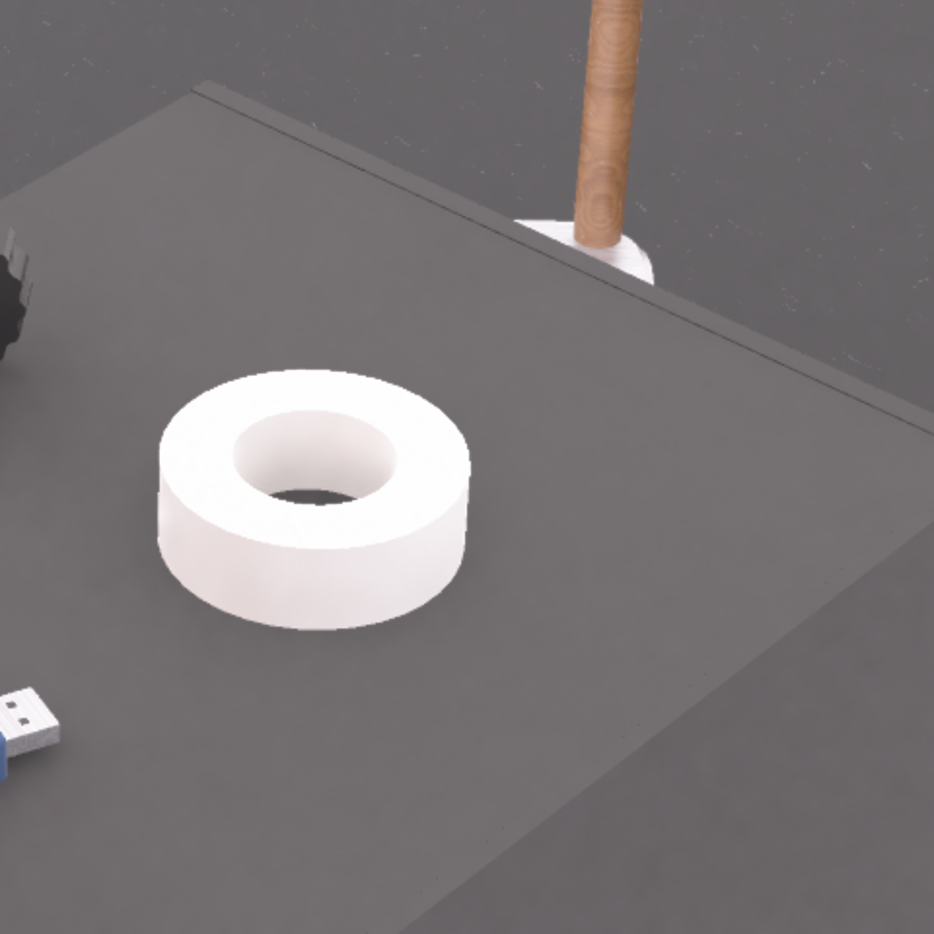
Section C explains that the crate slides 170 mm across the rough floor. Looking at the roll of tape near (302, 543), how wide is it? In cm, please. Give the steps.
Distance from the camera: about 86.6 cm
Edge pixels: (161, 495), (466, 504)
Apparent size = sqrt((466 - 161)^2 + (504 - 495)^2) = 305 px
Focal length: about 4560 px
Physical size = distance from the camera * apparent size / focal length = 86.6 * 305 / 4560 = 5.8 cm
